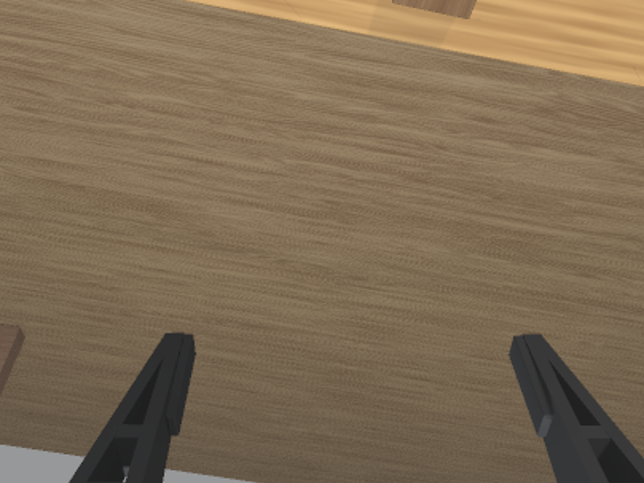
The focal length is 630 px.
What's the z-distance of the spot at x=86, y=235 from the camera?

208.5 centimeters.

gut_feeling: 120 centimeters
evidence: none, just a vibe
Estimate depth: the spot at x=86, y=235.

208.5 centimeters.

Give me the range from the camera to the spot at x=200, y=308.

241.4 centimeters.

